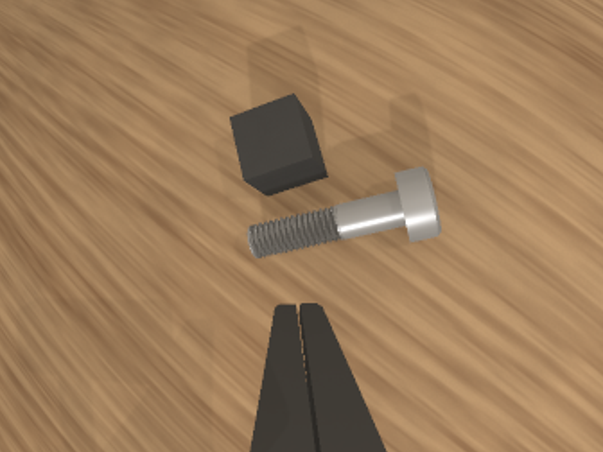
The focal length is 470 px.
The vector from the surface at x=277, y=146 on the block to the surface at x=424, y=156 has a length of 2.7 inches.
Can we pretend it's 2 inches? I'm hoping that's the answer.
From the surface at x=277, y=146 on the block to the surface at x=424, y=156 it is 2.7 inches.
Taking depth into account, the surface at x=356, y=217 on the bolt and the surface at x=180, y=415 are 5.3 inches apart.
